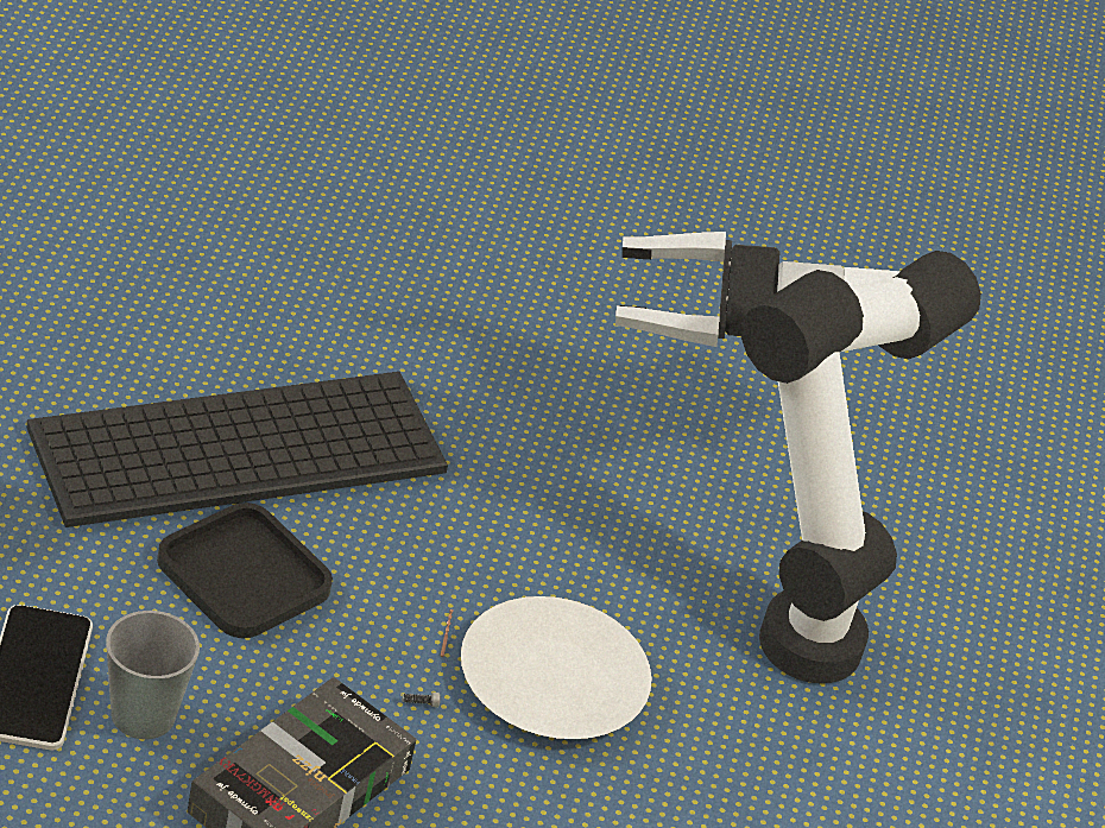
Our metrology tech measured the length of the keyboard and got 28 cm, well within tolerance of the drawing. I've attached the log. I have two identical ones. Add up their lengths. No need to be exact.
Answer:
That would be 56 cm.
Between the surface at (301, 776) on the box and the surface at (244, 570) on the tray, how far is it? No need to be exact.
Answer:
Straight line: 21 cm.
